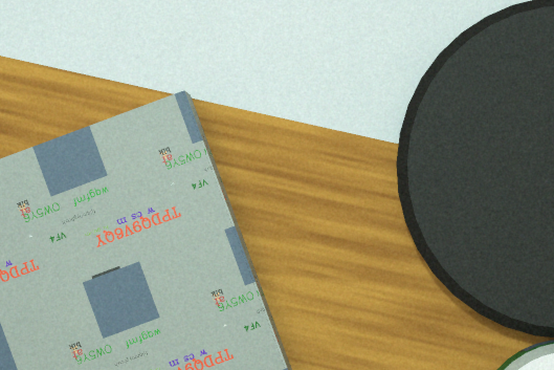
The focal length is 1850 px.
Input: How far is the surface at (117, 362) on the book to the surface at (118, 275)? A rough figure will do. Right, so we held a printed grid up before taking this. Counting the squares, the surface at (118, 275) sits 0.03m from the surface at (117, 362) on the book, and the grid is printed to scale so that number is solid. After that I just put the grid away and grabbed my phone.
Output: 0.03m
